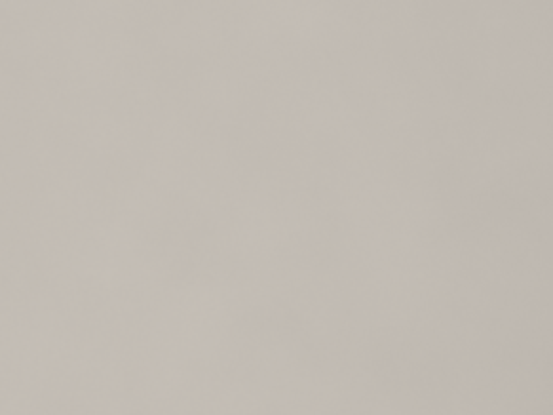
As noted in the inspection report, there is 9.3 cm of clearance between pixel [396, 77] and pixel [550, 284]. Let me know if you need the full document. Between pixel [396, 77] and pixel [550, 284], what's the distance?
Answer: 9.3 cm
